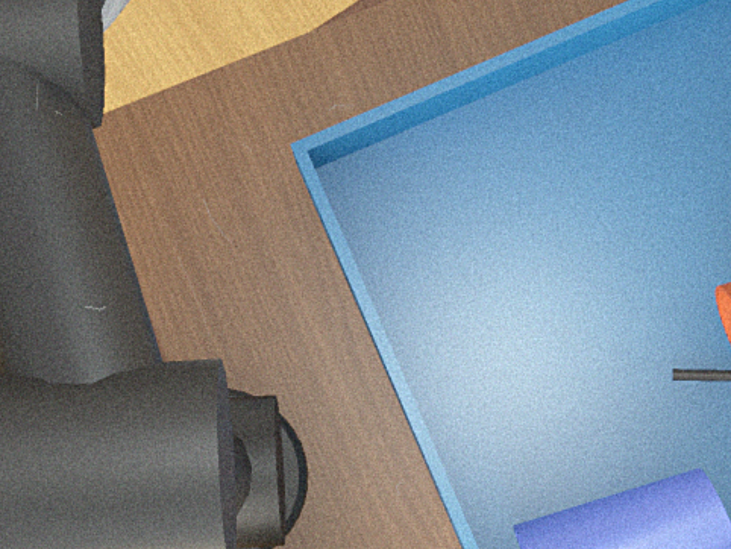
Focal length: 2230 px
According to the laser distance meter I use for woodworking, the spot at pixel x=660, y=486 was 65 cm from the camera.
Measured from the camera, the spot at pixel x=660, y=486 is 65 cm away.
